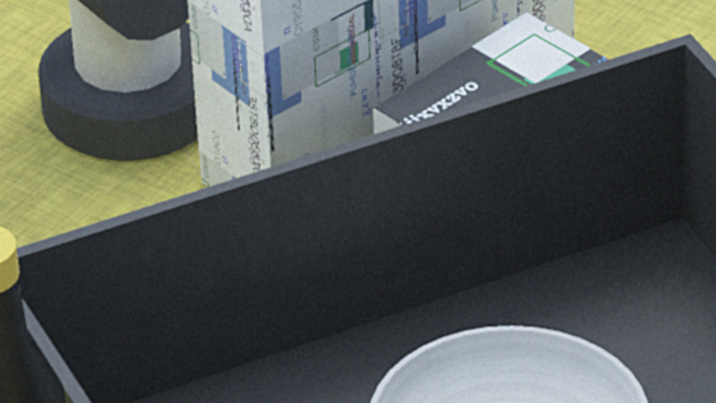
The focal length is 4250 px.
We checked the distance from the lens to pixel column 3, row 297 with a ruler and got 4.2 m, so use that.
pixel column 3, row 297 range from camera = 4.2 m
